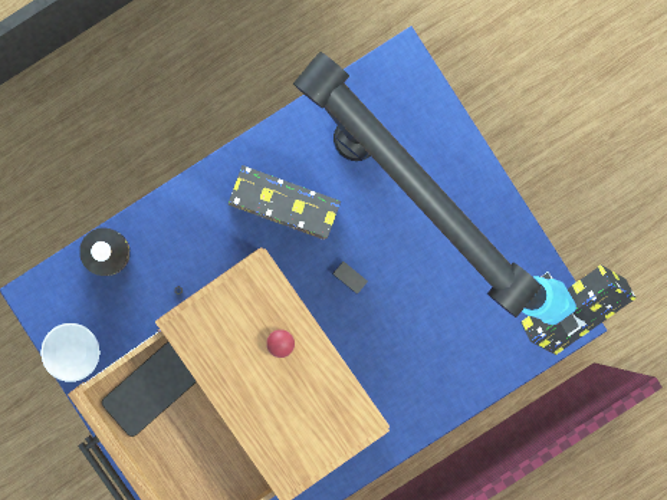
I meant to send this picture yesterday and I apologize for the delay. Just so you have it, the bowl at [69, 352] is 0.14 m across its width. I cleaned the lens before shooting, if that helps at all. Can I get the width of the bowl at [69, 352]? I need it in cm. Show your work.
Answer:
Actual size = 14.0 cm (given)
No estimate is needed, so the answer is 14.0 cm.
